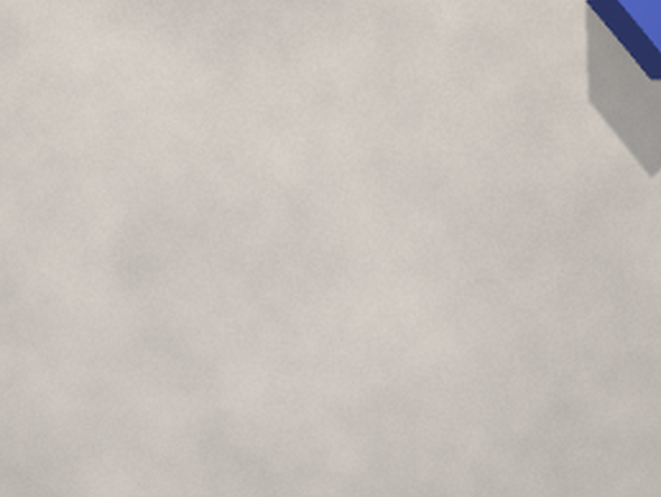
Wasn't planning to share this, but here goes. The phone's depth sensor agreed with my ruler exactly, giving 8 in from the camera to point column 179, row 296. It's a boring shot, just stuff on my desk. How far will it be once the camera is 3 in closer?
5 in.

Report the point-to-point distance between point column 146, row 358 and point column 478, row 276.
3 in.

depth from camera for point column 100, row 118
8 in.

